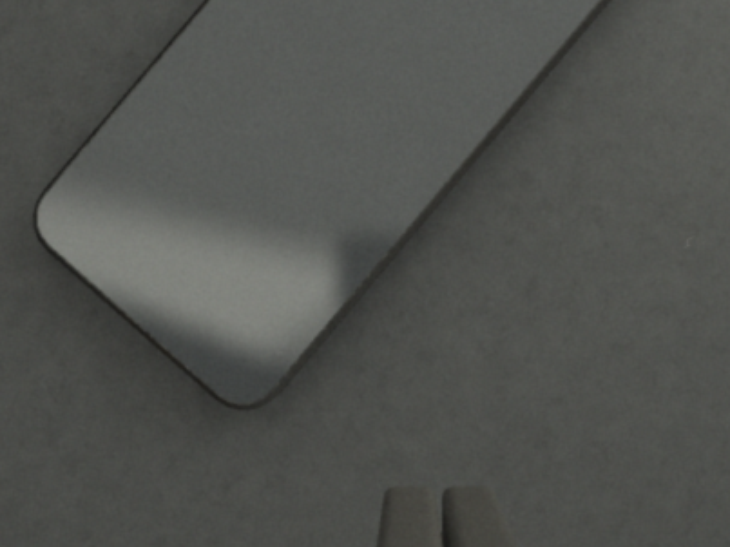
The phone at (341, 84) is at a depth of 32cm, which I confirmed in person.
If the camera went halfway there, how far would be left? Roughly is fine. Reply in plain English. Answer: Going by the figure you gave, it's 16cm.
